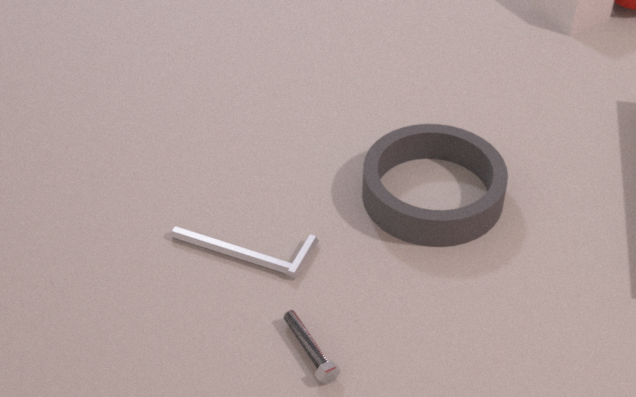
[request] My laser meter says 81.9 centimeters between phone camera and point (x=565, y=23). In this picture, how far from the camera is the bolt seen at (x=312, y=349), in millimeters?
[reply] around 579 mm
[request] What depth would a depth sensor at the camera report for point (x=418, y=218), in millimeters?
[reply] around 636 mm
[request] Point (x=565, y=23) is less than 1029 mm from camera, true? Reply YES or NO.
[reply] YES
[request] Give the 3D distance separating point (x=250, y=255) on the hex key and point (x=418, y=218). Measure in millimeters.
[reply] around 108 mm
